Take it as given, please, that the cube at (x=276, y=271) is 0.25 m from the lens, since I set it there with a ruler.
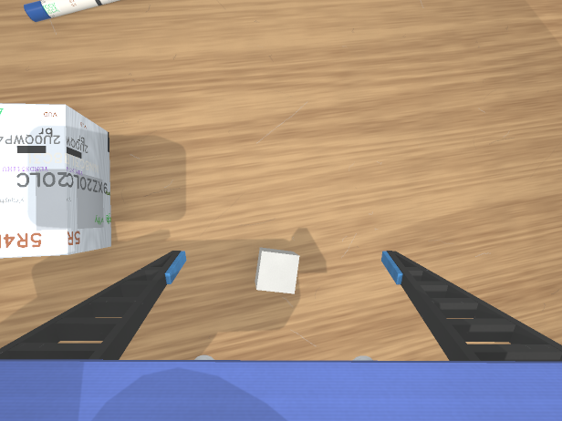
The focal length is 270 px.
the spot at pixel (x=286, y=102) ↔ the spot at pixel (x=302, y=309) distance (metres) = 0.219
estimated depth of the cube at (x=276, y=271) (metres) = 0.25
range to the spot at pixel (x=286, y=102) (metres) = 0.293
